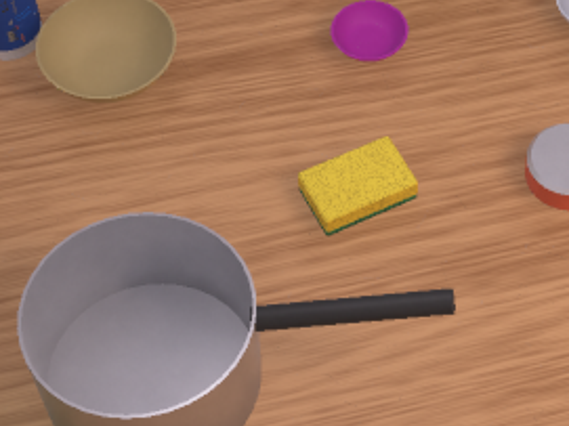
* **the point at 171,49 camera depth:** 1.72 metres
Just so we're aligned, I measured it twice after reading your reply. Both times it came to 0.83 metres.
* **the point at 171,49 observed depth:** 0.83 metres
